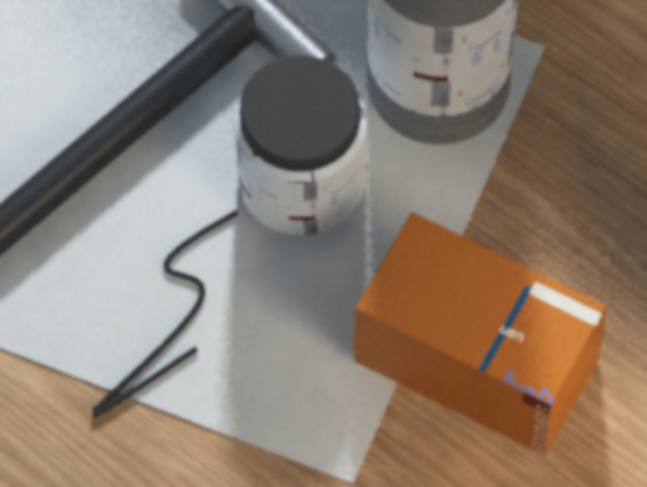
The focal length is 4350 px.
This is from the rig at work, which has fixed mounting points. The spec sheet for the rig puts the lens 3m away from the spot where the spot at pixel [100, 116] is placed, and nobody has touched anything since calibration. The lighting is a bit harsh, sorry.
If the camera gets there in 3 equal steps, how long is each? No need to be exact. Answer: 1m
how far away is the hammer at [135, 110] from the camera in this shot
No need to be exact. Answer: 3m
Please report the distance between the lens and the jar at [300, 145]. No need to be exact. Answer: 2.9m
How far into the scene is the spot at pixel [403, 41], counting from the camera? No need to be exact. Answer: 2.9m
